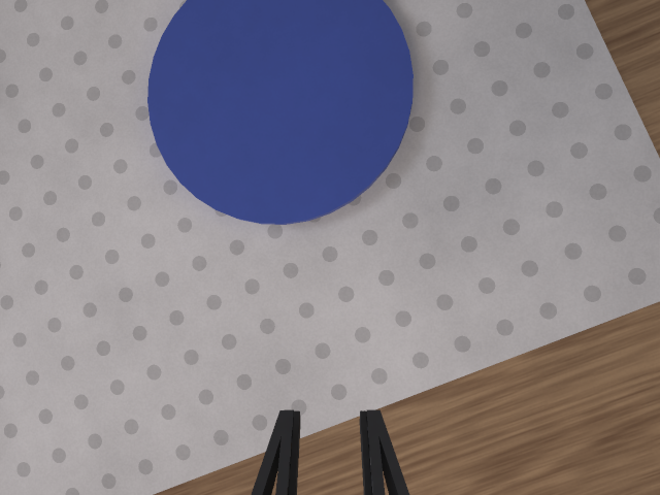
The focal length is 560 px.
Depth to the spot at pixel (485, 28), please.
About 186 mm.
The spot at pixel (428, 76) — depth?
It's about 188 mm away.
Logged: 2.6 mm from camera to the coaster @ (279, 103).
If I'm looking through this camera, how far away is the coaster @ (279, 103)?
It looks closer to 190 mm, so I'd double-check that 2.6 mm.
